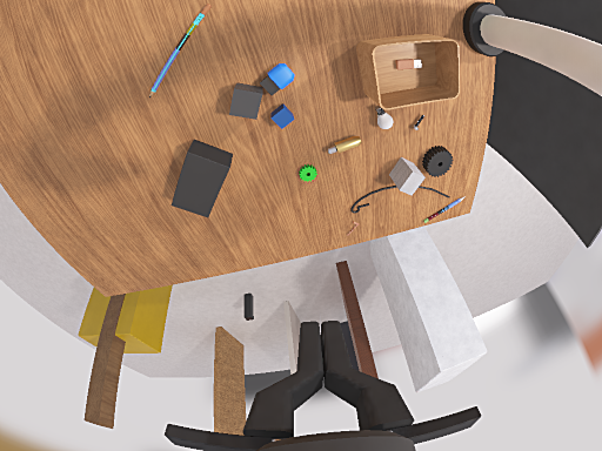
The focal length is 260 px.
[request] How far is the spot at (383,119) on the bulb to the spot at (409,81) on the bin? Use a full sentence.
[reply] From the spot at (383,119) on the bulb to the spot at (409,81) on the bin it is 72 mm.
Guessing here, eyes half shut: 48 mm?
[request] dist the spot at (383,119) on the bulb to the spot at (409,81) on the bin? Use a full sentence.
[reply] The direct distance between the spot at (383,119) on the bulb and the spot at (409,81) on the bin works out to 72 mm.
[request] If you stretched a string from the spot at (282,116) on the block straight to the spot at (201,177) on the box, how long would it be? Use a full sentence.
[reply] Measured point to point, the spot at (282,116) on the block and the spot at (201,177) on the box are 141 mm apart.
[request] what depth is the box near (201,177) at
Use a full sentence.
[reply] The camera sees the box near (201,177) at a depth of 350 mm.
